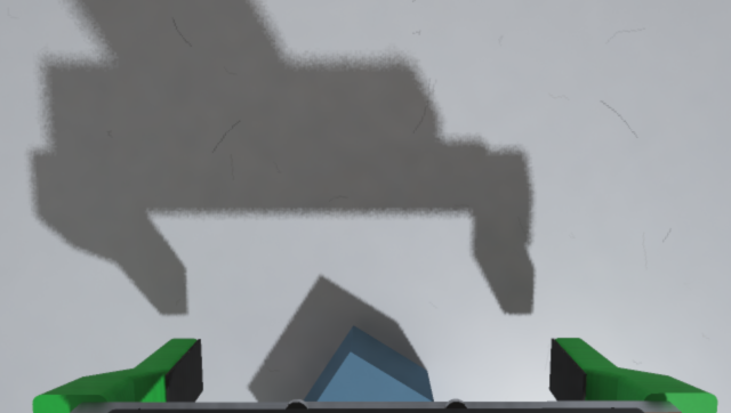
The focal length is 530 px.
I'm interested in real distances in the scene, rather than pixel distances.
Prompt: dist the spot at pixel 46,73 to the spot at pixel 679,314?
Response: 0.224 m

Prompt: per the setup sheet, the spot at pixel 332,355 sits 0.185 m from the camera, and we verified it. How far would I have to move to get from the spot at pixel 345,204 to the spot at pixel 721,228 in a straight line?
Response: 0.127 m

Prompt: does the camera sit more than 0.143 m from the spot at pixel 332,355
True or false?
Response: true

